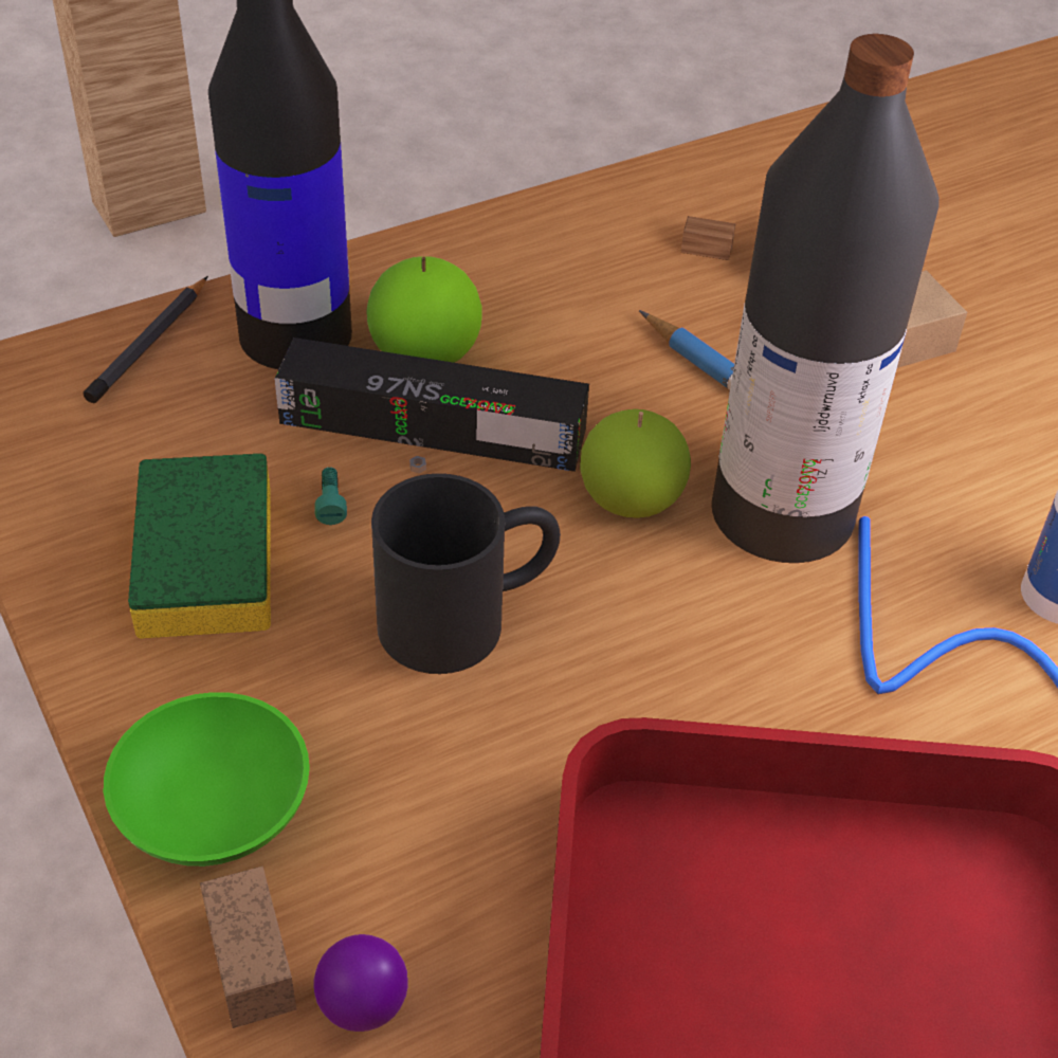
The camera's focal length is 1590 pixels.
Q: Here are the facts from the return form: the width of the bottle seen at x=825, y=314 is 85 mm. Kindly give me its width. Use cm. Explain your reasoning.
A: True size: about 8.5 cm (as stated)
So the width is 8.5 cm.
